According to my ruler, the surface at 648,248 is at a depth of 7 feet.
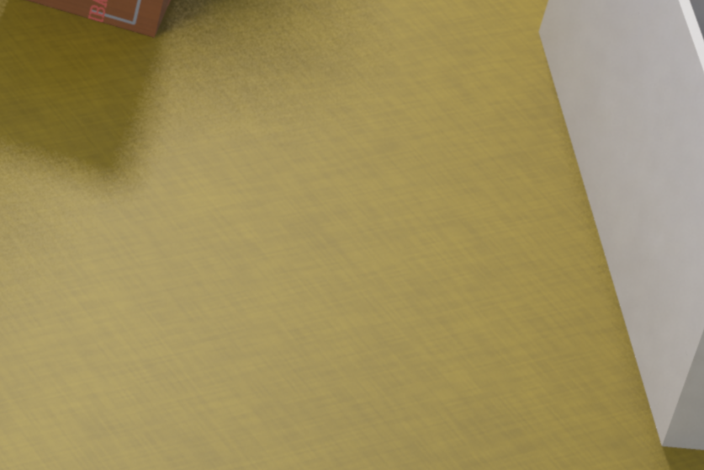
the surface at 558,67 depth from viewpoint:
8 feet
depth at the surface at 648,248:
7 feet
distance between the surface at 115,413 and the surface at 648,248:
1 foot
